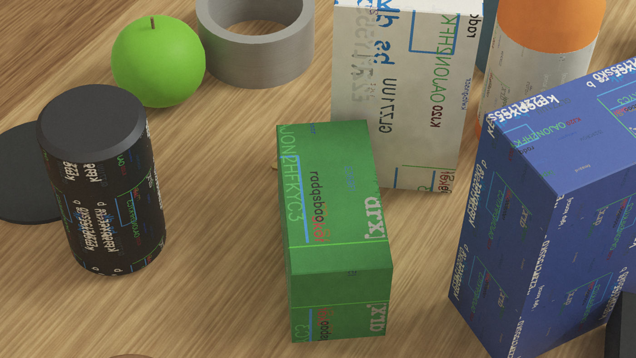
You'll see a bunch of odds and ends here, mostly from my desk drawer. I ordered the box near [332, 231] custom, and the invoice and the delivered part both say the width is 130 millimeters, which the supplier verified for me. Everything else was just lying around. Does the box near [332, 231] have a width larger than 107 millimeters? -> Yes.
